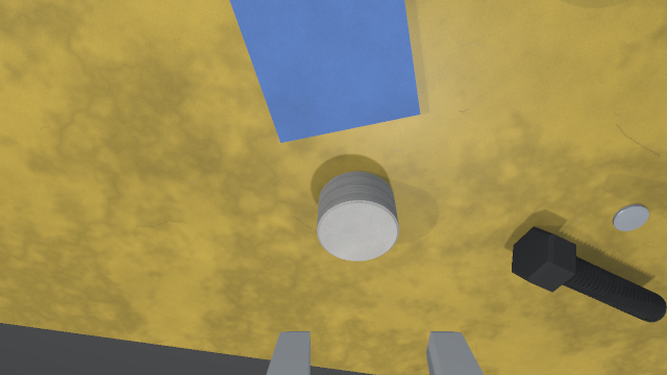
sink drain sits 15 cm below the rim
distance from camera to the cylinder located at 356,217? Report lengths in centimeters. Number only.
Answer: 23.6
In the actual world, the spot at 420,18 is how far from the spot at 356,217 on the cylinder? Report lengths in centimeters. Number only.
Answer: 10.1
